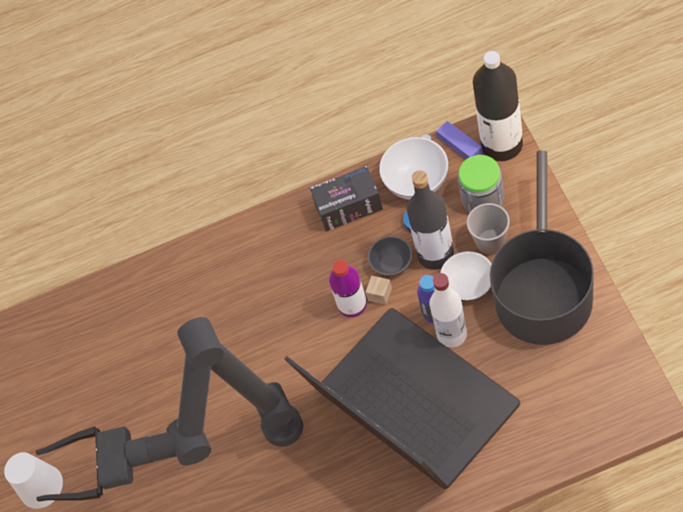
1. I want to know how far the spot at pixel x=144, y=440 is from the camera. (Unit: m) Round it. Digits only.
2.8
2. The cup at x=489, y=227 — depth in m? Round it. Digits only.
3.3
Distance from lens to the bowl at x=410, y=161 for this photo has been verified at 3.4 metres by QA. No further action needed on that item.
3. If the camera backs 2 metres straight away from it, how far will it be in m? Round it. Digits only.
5.4
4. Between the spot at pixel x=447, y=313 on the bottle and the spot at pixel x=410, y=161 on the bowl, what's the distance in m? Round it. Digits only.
0.5
